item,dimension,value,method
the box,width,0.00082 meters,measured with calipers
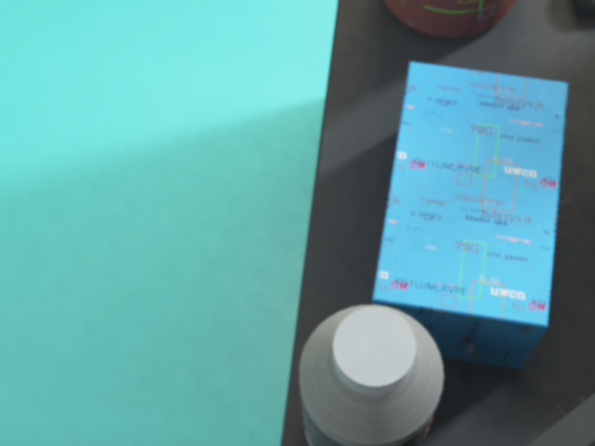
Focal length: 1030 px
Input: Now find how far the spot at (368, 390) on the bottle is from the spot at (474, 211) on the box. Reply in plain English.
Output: ~0.113 meters
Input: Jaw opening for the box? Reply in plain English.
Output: It looks closer to 0.073 meters, so I'd double-check that 0.00082 meters.
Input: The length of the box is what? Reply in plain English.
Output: It comes to about 0.134 meters.
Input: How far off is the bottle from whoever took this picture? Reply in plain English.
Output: That's 0.373 meters.
